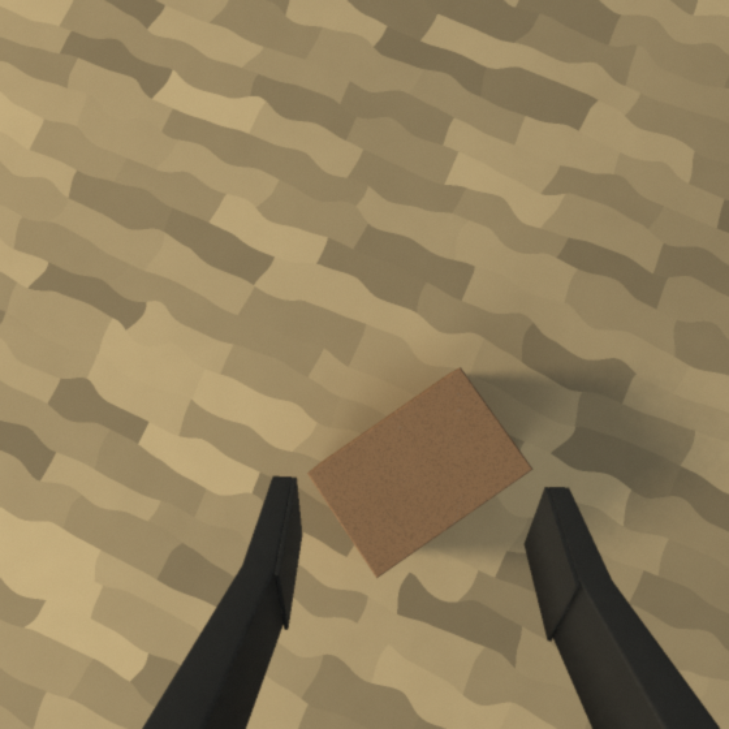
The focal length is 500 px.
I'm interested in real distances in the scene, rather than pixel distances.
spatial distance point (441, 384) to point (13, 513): 24.8 centimeters.
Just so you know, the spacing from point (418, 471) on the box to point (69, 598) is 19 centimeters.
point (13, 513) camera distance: 25.7 centimeters.
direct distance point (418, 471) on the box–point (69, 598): 19 centimeters.
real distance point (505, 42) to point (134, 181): 21.2 centimeters.
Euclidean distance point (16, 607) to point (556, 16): 41.5 centimeters.
